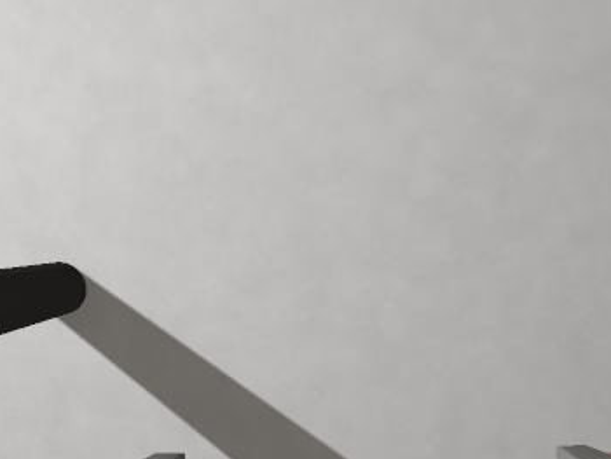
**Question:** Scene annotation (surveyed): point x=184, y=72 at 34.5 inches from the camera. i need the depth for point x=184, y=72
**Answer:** 34.5 inches

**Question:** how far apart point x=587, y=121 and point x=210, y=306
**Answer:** approx. 25.3 inches

